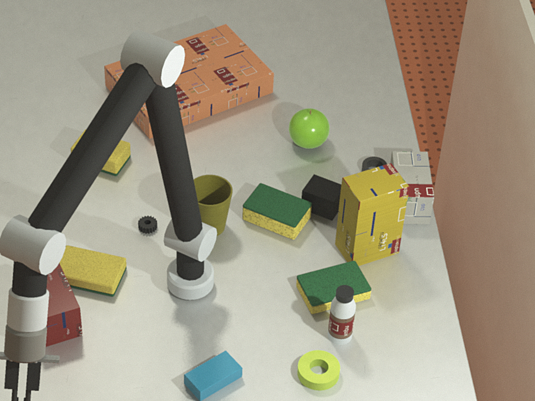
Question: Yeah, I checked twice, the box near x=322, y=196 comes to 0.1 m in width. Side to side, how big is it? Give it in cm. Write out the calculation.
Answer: Physical size = 10.0 cm, as given
No estimate is needed, so the answer is 10.0 cm.
